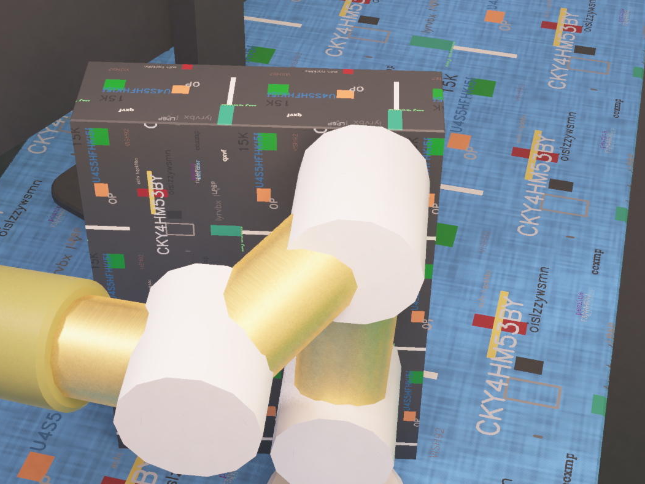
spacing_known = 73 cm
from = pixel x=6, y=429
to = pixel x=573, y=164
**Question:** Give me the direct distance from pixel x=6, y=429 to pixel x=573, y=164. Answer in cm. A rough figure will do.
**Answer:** 73 cm

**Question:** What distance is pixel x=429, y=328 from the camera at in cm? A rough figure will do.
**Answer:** 132 cm

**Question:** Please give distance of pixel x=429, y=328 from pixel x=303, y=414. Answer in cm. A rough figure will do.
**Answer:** 38 cm

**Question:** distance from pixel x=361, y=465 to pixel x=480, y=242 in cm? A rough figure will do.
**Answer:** 49 cm

